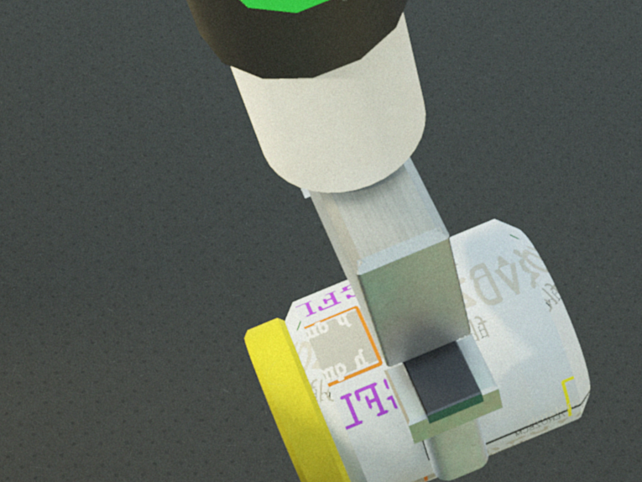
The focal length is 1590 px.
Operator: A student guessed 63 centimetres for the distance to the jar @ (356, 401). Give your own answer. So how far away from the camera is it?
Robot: 51 centimetres
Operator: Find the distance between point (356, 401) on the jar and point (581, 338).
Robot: 151 centimetres
